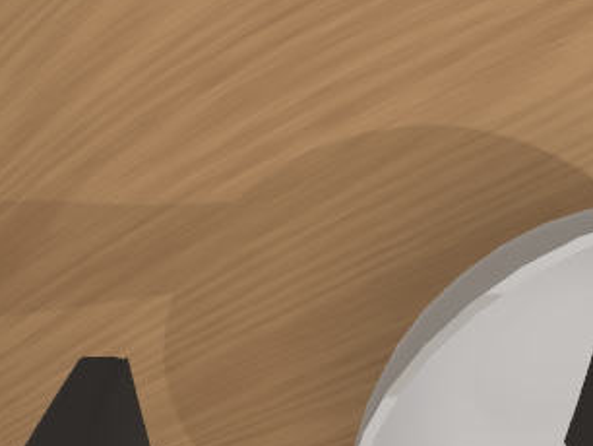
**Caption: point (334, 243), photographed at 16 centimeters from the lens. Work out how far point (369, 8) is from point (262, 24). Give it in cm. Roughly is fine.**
approximately 3 centimeters

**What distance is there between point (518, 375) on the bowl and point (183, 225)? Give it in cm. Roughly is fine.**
approximately 12 centimeters

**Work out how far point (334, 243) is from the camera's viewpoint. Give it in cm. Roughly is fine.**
16 centimeters

